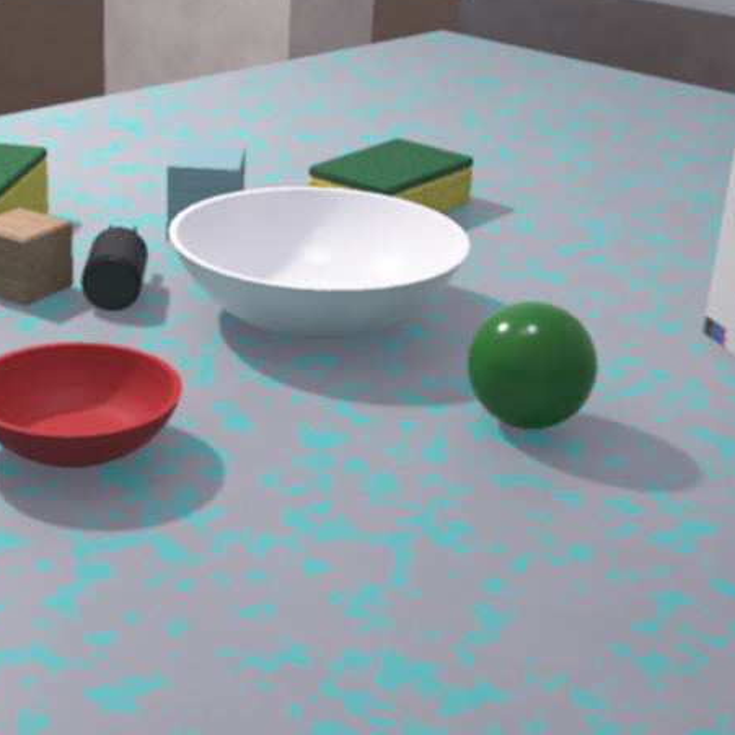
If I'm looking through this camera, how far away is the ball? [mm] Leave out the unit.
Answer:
567
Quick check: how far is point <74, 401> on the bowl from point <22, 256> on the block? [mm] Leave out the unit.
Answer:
122
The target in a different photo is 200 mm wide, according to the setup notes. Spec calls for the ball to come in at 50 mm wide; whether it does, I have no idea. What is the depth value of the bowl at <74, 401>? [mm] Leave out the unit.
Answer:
595
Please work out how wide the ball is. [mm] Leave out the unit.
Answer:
51
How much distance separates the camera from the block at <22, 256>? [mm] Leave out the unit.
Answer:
691
